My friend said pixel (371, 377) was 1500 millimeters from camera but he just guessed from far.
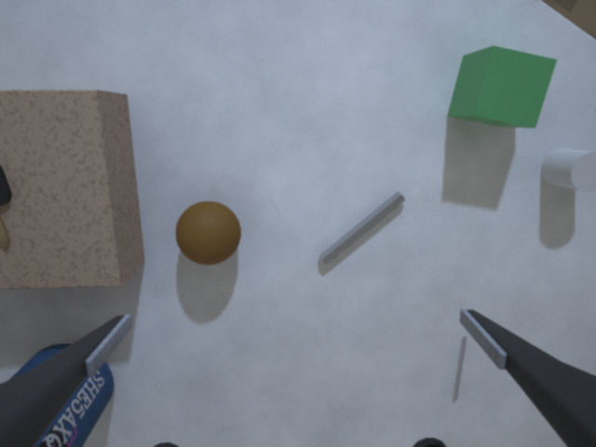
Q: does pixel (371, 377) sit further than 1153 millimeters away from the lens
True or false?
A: false
